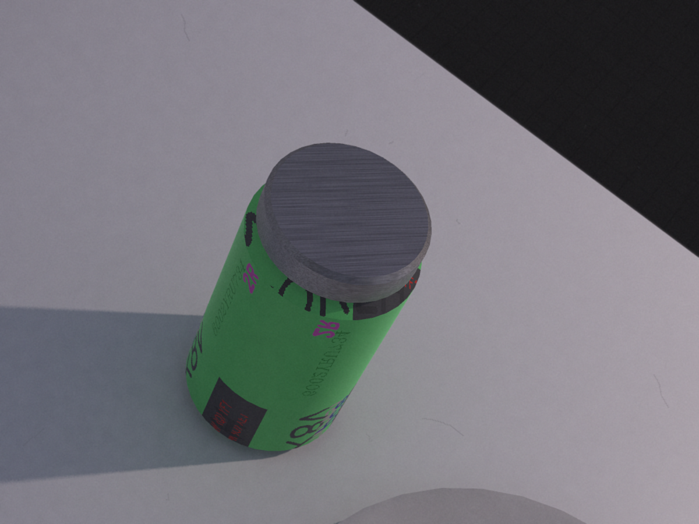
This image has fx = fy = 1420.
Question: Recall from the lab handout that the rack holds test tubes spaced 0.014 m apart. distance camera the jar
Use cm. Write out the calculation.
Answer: True span: about 6.4 cm
Opposite edges: (224, 264), (387, 332)
Span in pixels = sqrt((387 - 224)^2 + (332 - 264)^2) = 177 px
Depth = focal length * true span / span in pixels = 1420 * 6.4 / 177 = 51.3 cm
